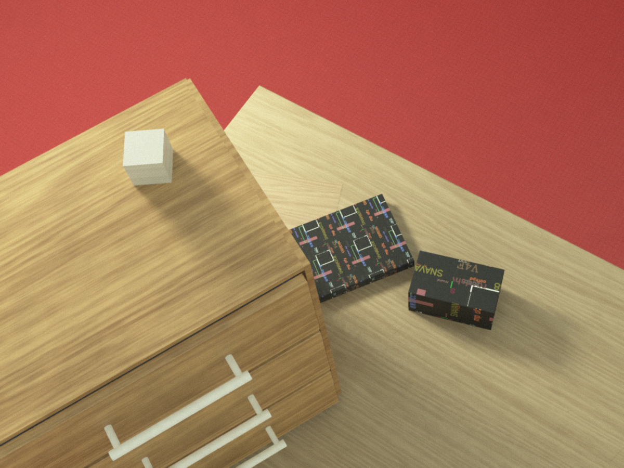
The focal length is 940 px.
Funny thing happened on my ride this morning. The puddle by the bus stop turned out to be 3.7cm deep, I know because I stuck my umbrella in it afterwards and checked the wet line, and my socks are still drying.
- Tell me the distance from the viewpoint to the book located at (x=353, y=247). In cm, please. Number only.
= 145
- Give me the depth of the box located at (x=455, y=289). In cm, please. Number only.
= 134.9
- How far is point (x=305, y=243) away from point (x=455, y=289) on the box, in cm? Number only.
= 25.1
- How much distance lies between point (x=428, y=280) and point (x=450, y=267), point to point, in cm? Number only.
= 3.7
